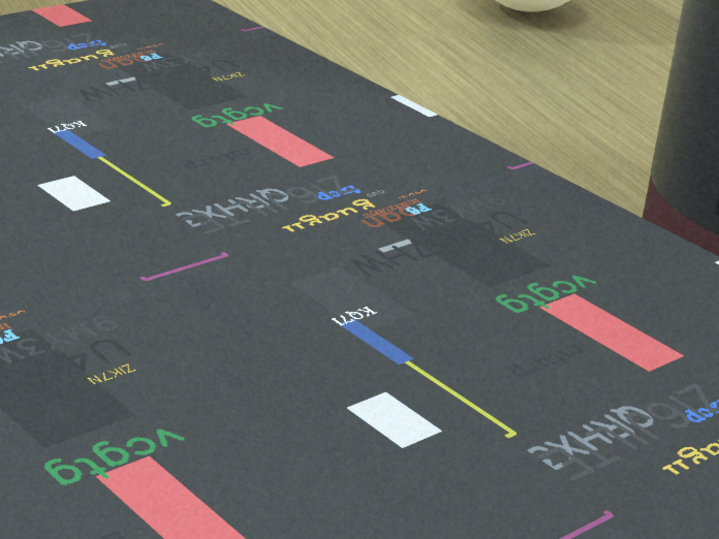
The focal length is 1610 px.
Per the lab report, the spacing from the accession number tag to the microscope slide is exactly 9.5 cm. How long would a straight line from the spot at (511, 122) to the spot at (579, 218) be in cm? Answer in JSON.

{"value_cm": 8.3}

